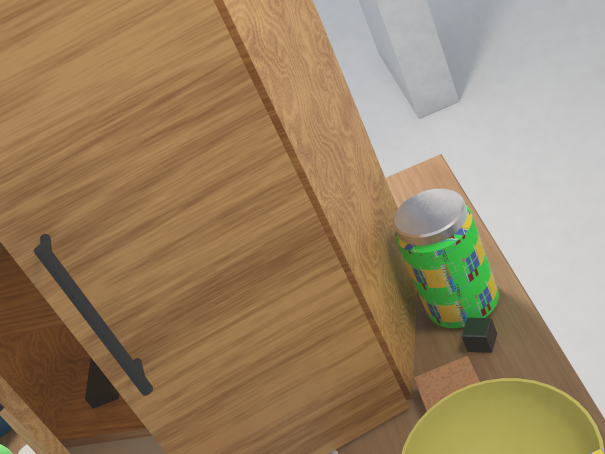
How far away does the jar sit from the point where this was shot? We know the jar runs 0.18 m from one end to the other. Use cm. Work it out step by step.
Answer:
Physical size ≈ 18.0 cm (given)
Opposite edges: (419, 192), (472, 317)
Size in the image = √((472 − 419)² + (317 − 192)²) = 136 px
Focal length ≈ 830 px
Distance = focal length × physical size ÷ size in the image = 830 × 18.0 ÷ 136 = 109.9 cm
